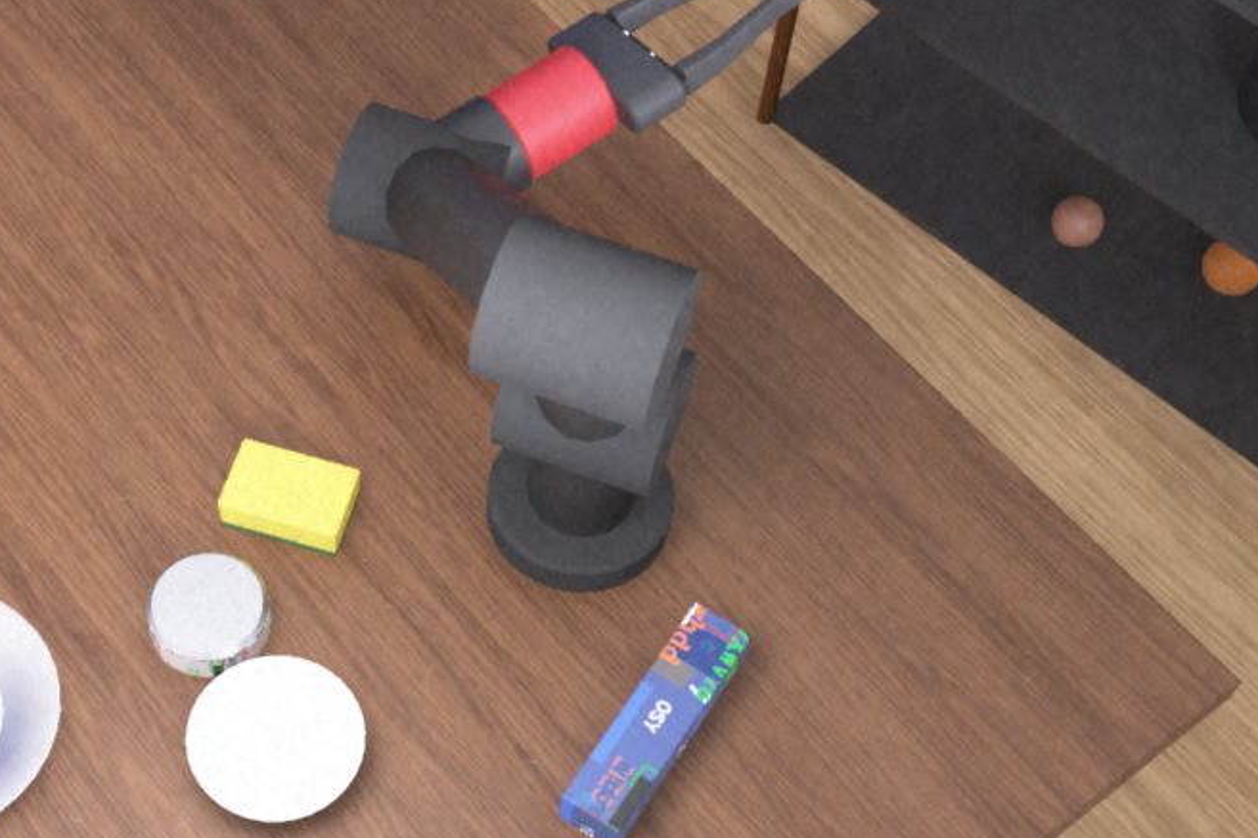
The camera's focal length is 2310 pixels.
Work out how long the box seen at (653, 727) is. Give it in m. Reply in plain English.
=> The longest visible dimension of the box seen at (653, 727) is 0.18 m.
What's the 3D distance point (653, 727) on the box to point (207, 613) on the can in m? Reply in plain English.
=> The segment joining point (653, 727) on the box and point (207, 613) on the can has a length of 0.31 m.
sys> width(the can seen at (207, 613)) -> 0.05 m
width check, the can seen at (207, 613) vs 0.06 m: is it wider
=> nope
